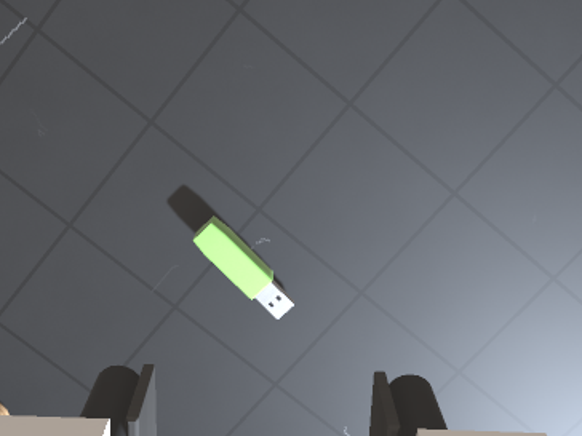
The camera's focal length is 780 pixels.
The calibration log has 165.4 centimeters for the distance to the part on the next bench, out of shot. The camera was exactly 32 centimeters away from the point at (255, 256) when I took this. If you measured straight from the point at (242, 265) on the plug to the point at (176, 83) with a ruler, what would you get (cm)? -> Approx. 7.7 centimeters
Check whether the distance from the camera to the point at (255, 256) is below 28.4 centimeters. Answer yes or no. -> No
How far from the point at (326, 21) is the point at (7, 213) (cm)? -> Approx. 15.3 centimeters
